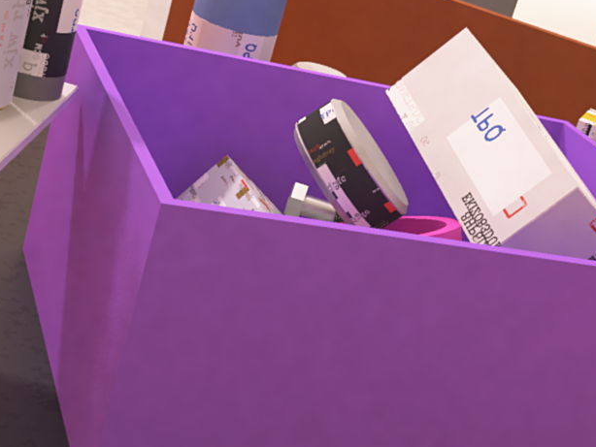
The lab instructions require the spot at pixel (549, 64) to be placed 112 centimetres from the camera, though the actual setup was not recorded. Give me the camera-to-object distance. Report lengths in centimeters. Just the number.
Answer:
144
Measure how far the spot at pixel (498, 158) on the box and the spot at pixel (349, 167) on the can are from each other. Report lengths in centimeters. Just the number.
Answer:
10
